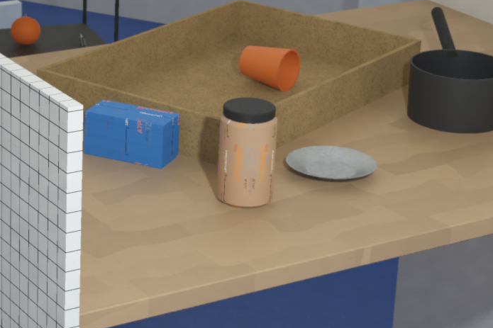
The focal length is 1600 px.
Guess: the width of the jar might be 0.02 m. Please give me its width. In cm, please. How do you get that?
Depth ≈ 231.6 cm
Opposite edges: (218, 151), (274, 154)
Apparent size = √((274 − 218)² + (154 − 151)²) = 56 px
Physical size = depth × apparent size / focal length = 231.6 × 56 / 1600 = 8.1 cm
